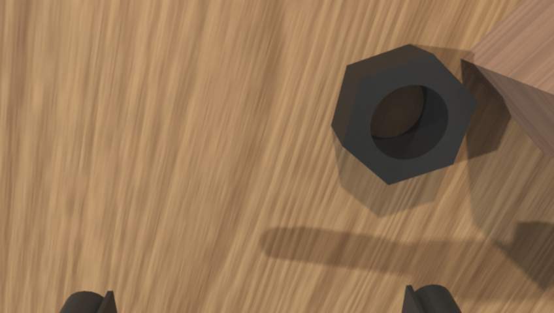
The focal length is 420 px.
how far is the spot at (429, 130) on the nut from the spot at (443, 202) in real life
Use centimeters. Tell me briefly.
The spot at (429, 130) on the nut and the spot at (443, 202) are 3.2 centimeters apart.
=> No need to estimate: it's 3.2 cm.
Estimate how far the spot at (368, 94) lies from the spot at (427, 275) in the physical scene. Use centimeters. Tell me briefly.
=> It comes to 7.8 cm.
